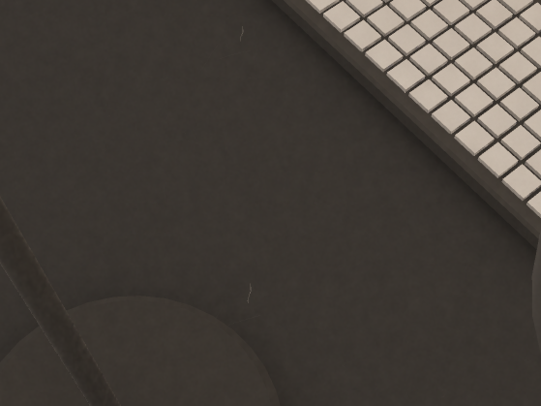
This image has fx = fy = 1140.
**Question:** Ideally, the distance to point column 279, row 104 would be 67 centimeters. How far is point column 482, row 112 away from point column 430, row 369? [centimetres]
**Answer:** 16

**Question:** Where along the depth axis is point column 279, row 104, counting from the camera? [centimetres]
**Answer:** 68

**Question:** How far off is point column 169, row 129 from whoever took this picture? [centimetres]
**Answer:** 67

